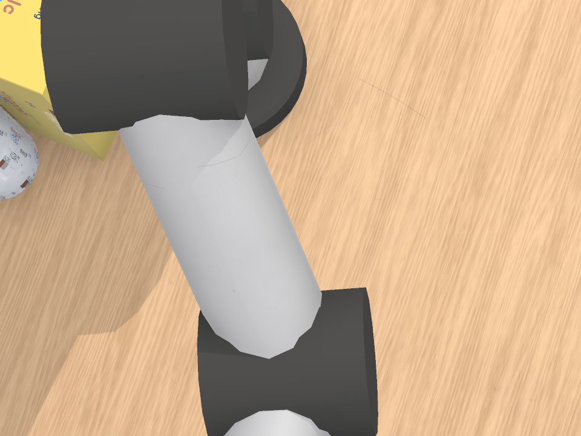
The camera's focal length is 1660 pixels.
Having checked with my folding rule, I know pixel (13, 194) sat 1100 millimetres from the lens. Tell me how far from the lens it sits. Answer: 1100 millimetres
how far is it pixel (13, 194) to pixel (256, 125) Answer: 171 millimetres
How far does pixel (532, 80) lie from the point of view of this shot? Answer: 1080 millimetres
